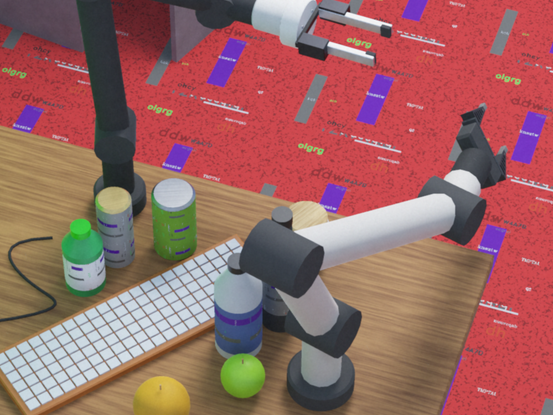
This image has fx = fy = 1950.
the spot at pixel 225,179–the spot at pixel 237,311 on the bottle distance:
4.8 feet
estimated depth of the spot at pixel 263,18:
9.3 feet
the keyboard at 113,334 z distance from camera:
9.4 feet
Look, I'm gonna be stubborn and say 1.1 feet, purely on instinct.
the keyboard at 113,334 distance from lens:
9.4 feet
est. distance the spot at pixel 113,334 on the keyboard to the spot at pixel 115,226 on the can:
0.5 feet
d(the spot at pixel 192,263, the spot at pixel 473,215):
1.5 feet
